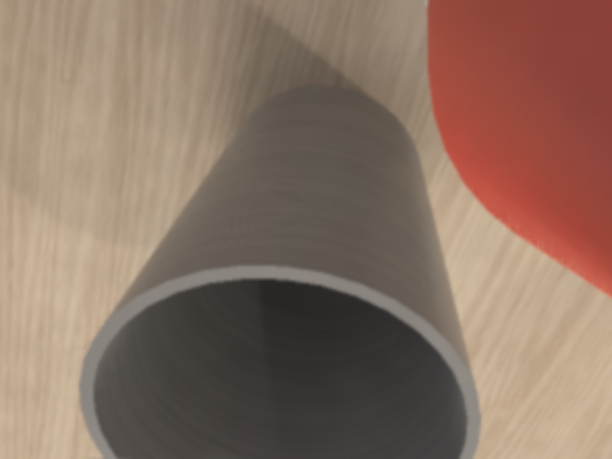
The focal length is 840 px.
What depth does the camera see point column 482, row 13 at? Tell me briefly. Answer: Depth: 8.9 centimeters.
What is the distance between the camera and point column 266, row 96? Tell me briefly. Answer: 26.3 centimeters, roughly.
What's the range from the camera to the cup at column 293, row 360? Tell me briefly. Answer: Depth: 25.2 centimeters.
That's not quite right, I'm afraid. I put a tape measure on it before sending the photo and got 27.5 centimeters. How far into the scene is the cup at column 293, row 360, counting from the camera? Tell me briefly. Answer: 27.5 centimeters, going by the figure you gave.
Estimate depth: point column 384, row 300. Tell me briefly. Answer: 17.7 centimeters.
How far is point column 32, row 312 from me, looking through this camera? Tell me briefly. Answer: It's 35.3 centimeters away.
